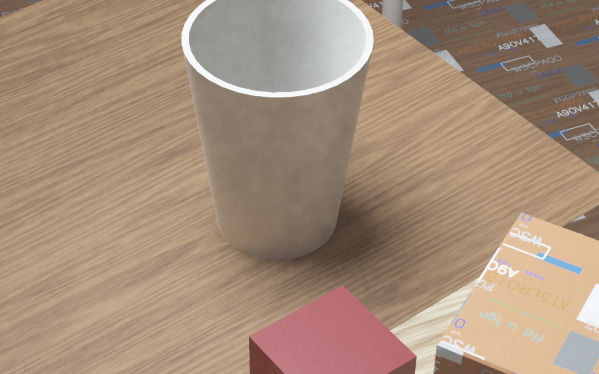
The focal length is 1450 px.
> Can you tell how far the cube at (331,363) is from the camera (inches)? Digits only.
22
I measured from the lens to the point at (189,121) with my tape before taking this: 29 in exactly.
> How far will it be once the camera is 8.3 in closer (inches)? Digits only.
20.7
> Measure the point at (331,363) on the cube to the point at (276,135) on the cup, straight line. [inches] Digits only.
4
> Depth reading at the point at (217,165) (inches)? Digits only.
24.9
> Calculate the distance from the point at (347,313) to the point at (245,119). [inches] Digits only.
3.6
